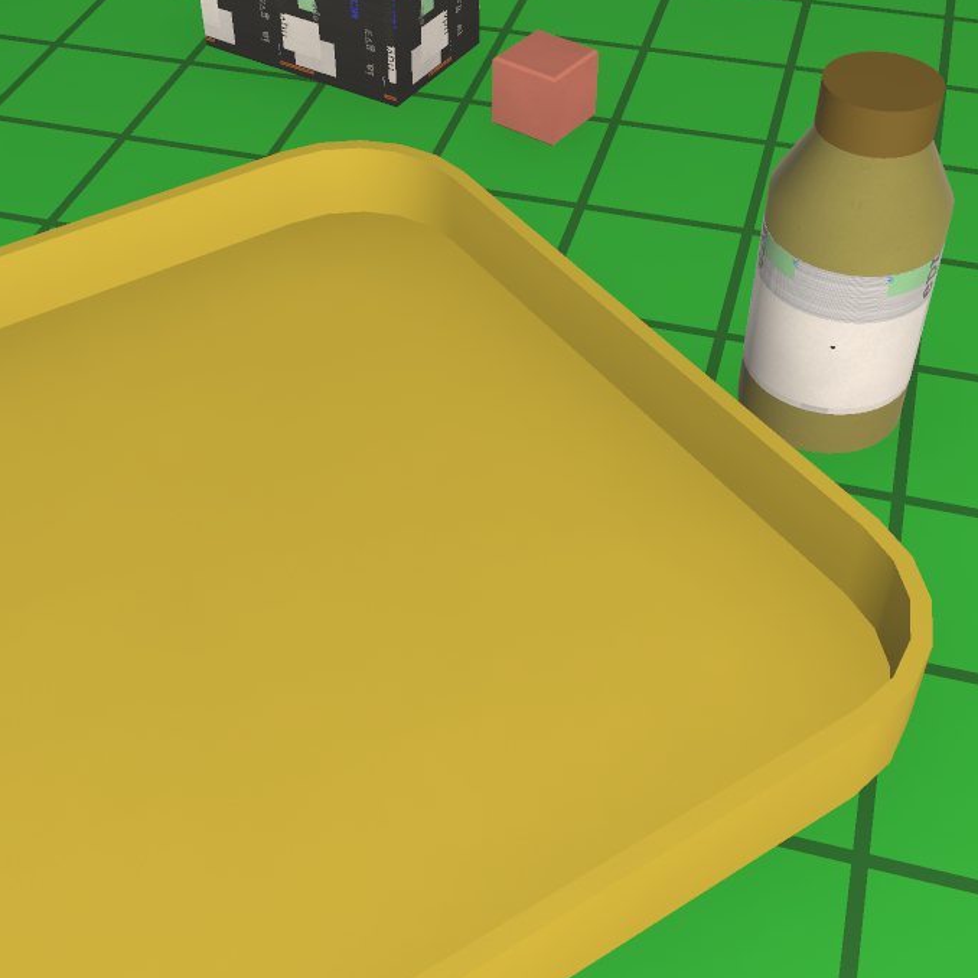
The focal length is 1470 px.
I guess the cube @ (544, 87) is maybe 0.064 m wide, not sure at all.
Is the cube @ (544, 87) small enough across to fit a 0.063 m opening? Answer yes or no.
yes
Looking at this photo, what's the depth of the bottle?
0.375 m
